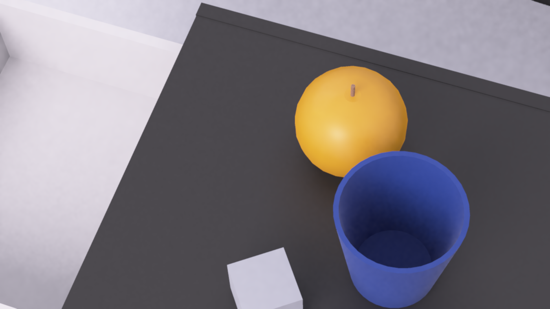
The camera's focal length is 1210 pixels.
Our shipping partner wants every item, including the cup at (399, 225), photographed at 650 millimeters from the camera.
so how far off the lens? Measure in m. 0.73 m.
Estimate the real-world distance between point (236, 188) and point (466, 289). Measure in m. 0.155 m.
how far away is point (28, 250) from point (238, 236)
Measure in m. 0.19 m.
